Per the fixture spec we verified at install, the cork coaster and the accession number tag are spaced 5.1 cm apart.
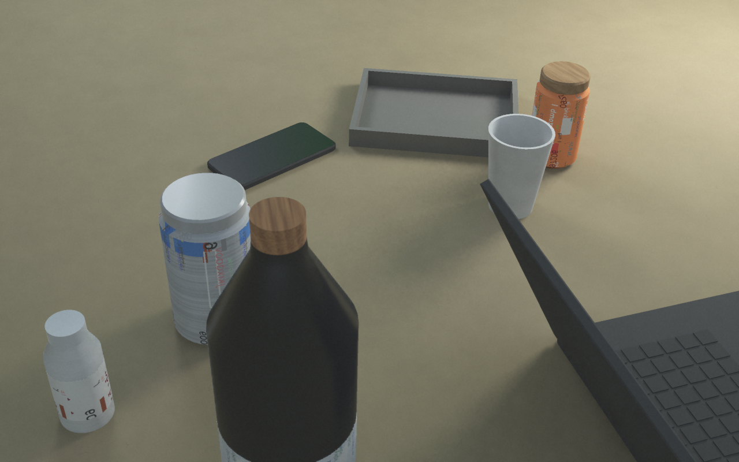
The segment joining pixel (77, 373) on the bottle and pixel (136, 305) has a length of 16.8 cm.
